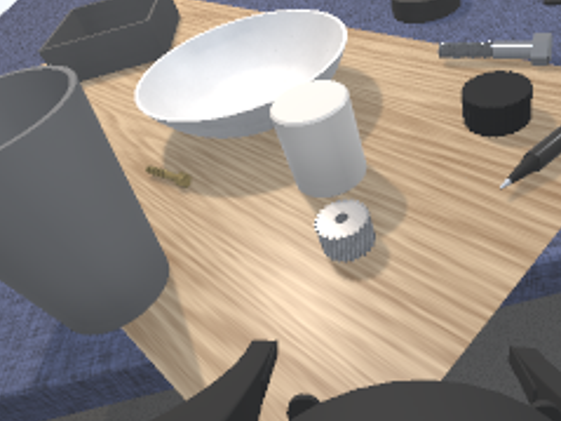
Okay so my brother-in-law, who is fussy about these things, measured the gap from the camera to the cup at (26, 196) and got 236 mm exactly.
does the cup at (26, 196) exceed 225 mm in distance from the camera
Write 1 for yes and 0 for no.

1

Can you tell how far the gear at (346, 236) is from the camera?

About 273 mm.

